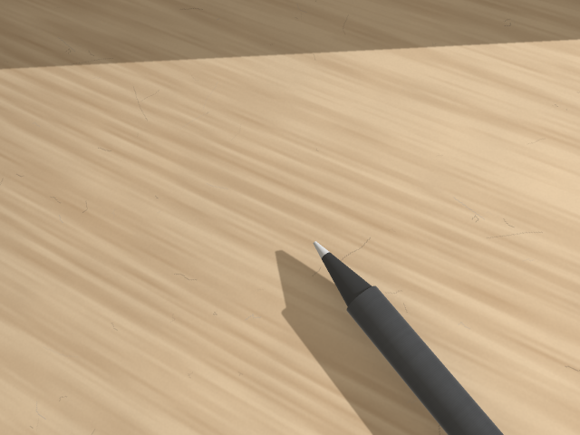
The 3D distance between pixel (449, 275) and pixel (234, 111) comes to 0.096 m.
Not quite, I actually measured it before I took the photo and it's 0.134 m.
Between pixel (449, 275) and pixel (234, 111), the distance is 0.134 m.
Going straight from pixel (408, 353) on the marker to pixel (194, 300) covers 0.096 m.
